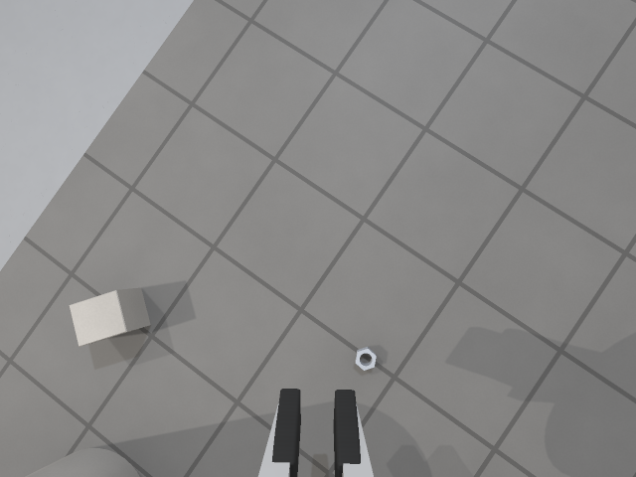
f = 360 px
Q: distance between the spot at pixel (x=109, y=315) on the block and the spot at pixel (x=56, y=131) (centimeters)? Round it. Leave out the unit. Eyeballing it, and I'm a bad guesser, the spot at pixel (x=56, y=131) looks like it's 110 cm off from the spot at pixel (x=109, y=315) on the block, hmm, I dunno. 136
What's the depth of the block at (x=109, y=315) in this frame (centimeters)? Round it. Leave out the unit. 18
